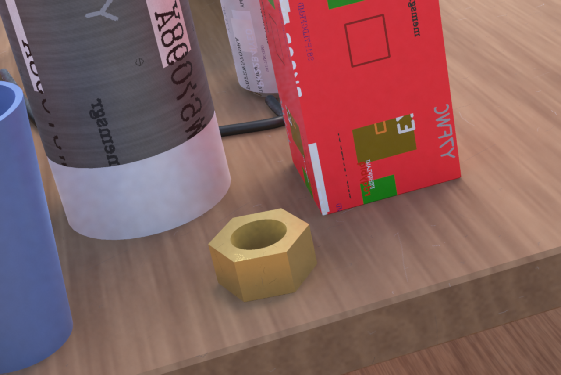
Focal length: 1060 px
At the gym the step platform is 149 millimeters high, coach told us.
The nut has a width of 44 millimeters.
